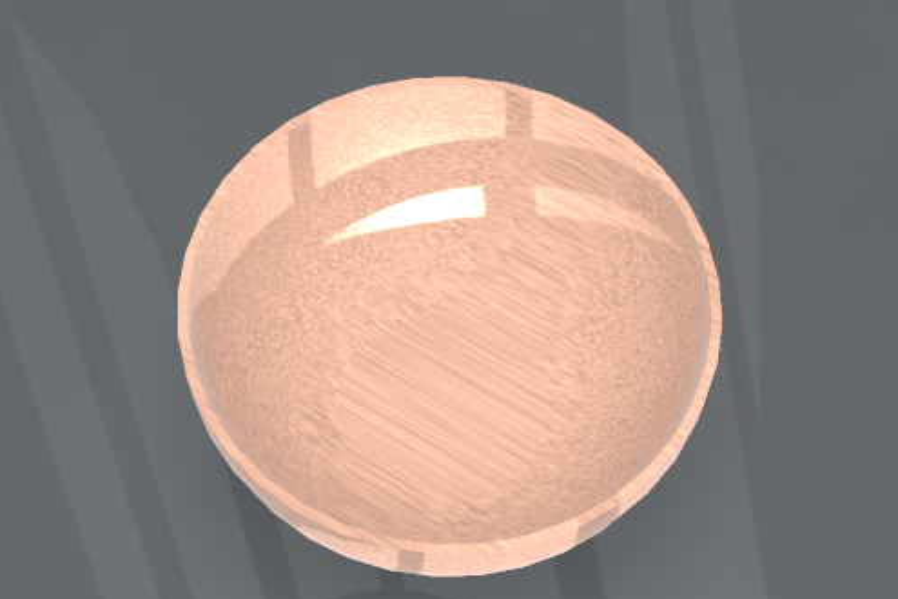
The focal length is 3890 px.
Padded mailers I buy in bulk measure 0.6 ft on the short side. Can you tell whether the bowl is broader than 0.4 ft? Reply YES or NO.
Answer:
YES.
